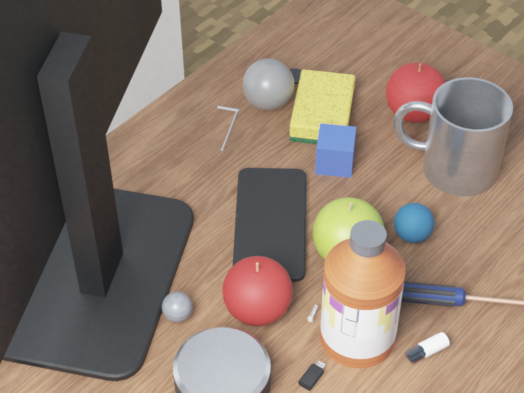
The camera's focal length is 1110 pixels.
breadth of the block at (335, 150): 3.8 cm
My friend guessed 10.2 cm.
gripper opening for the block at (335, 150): 3.8 cm
